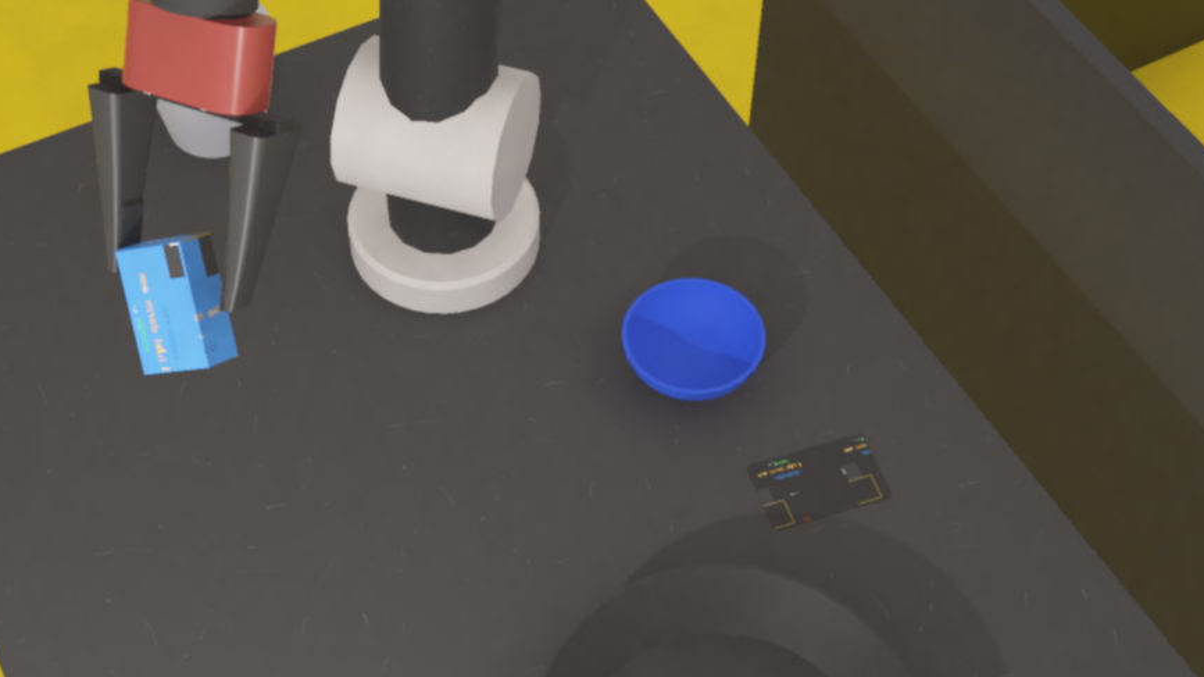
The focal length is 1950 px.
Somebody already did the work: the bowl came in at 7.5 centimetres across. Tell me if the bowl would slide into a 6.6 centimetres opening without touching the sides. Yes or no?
No.
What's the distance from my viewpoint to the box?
71.4 centimetres.
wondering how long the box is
4.9 centimetres.
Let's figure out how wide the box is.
3.4 centimetres.
